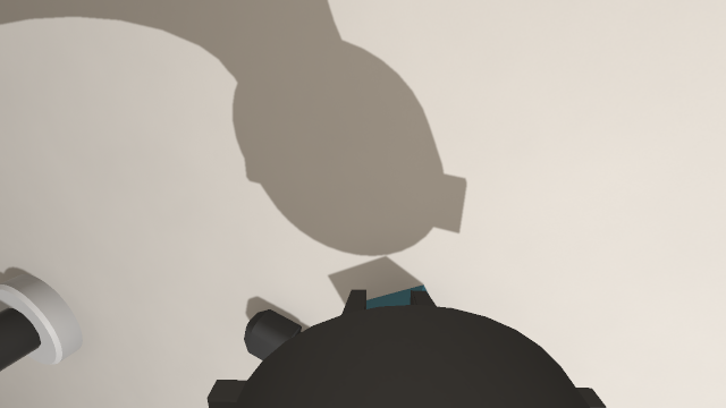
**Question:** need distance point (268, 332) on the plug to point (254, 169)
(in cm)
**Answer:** 9.5

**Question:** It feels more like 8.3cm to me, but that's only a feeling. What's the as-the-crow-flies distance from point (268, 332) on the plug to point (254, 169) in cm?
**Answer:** 9.5

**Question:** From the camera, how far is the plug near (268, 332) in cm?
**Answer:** 19

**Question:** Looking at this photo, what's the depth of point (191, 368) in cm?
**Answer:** 26.6

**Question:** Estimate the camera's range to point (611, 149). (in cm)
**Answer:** 11.8

